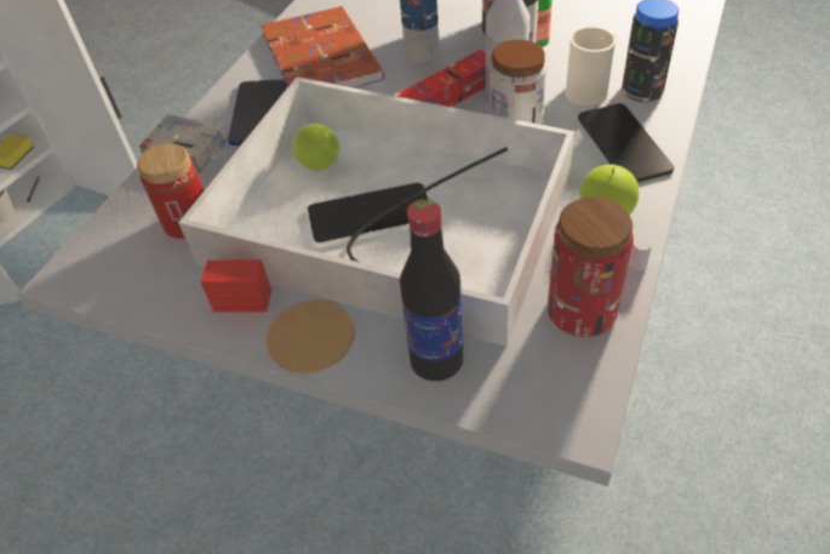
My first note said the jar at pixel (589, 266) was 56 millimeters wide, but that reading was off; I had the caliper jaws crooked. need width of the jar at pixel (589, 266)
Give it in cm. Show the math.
Distance ≈ 79.0 cm
Opposite edges: (552, 263), (627, 270)
Size in pixels = √((627 - 552)² + (270 - 263)²) = 75 px
Focal length ≈ 760 px
True size = distance · size in pixels / focal length = 79.0 · 75 / 760 = 7.8 cm
